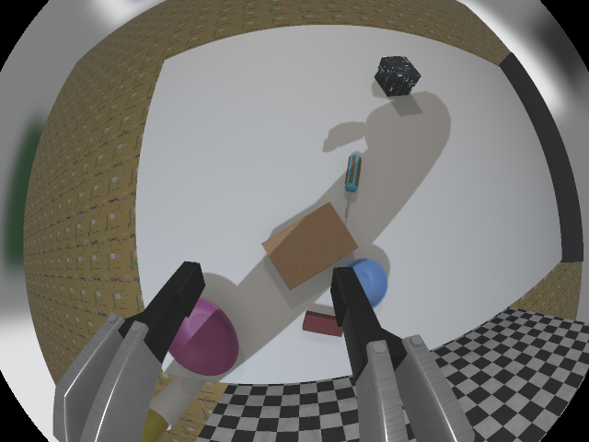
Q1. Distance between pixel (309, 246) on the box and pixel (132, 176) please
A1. 142.8 centimetres

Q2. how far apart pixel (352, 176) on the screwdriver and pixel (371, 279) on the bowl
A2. 17 centimetres

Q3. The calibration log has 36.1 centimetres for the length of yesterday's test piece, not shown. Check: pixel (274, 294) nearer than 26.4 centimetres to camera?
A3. no

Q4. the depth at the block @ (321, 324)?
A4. 29 centimetres

